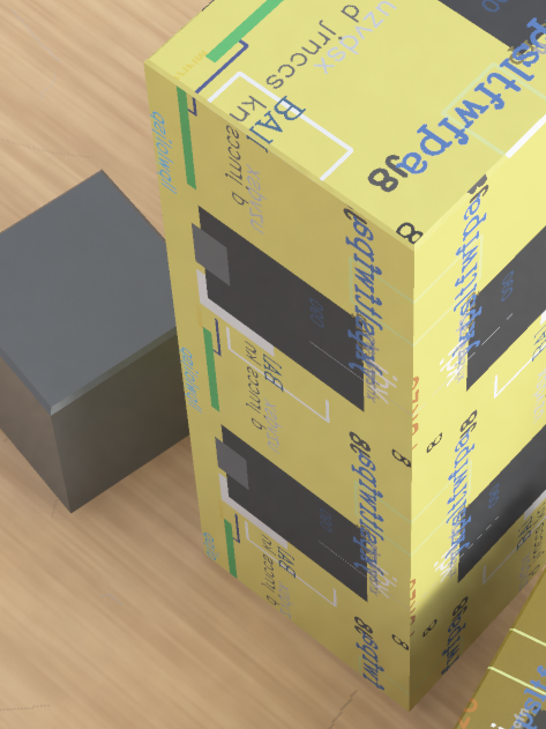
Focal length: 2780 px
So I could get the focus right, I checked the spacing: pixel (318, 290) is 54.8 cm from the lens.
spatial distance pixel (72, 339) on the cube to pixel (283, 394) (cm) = 9.8
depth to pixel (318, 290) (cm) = 54.8
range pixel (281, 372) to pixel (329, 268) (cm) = 5.6
